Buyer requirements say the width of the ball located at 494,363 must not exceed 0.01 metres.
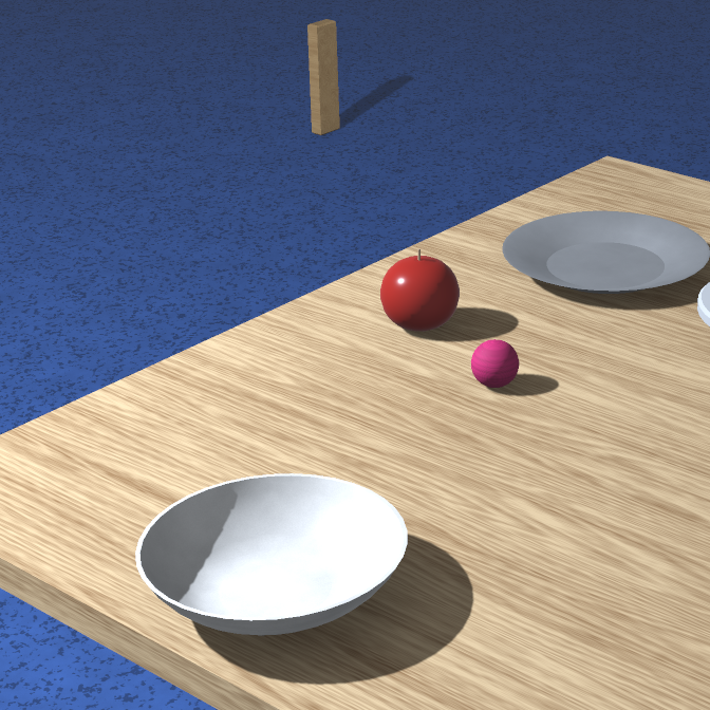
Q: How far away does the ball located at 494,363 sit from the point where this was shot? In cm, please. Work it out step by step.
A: Real size: about 3.8 cm
Edges: (471, 363), (518, 363)
Size in the image = 518 - 471 = 47 px
Focal length: about 1730 px
Distance = focal length * real size / size in the image = 1730 * 3.8 / 47 = 139.9 cm
